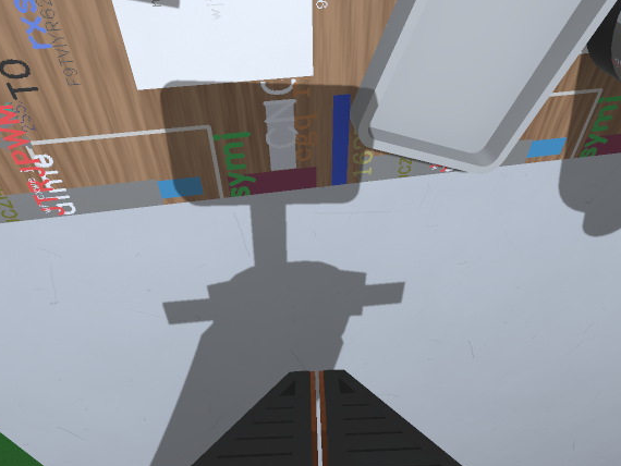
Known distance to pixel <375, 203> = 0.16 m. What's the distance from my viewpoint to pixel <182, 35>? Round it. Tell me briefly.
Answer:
That's 0.11 m.
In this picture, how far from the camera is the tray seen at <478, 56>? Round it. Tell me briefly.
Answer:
Depth: 0.13 m.
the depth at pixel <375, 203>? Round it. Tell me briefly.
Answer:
The depth is 0.16 m.
